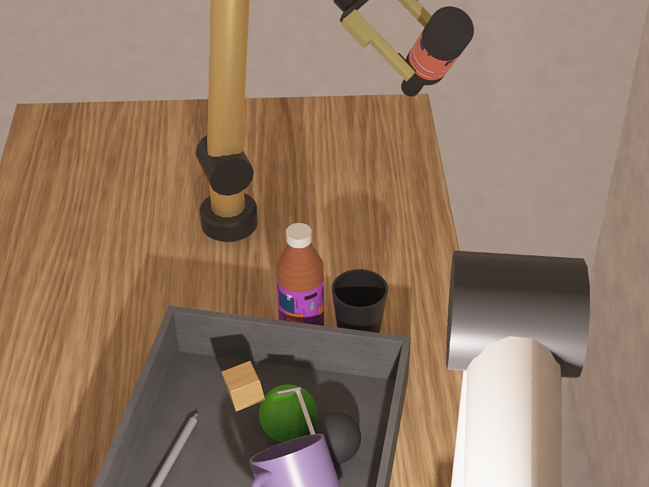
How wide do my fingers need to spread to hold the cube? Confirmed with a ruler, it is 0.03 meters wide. 0.03 meters.
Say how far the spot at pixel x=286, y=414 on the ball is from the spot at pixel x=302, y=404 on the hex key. 0.02 meters.
